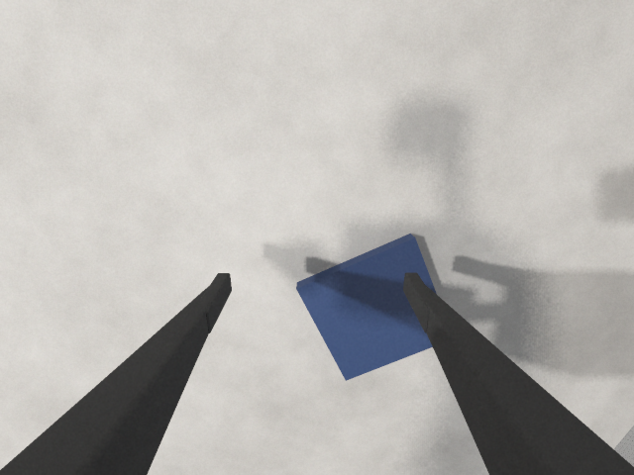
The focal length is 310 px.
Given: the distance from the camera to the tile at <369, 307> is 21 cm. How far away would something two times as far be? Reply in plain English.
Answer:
That would be 42 cm.
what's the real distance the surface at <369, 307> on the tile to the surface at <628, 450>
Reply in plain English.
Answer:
The distance from the surface at <369, 307> on the tile to the surface at <628, 450> is 185.7 cm.
